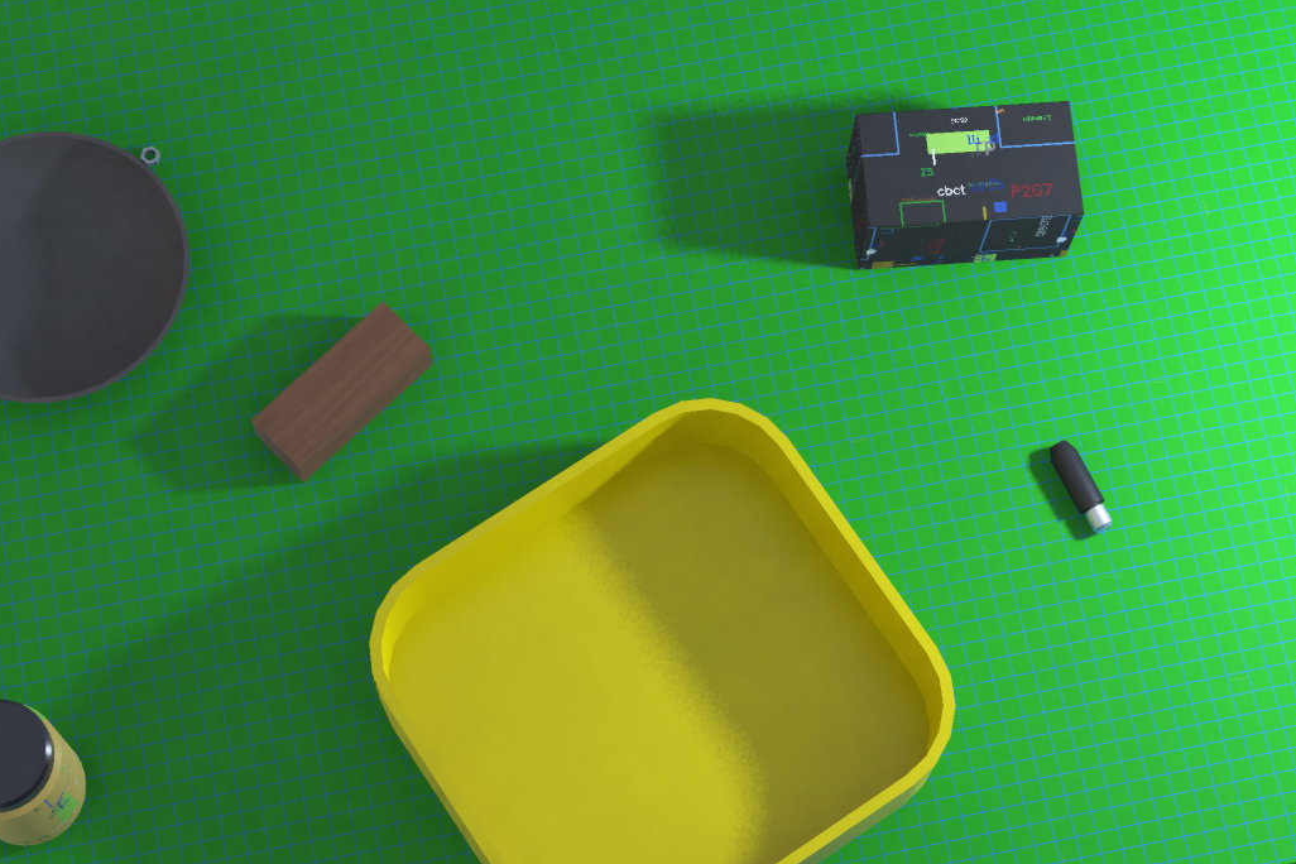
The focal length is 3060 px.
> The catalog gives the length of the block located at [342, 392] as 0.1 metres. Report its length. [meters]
0.1 metres
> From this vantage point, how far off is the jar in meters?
1.52 metres
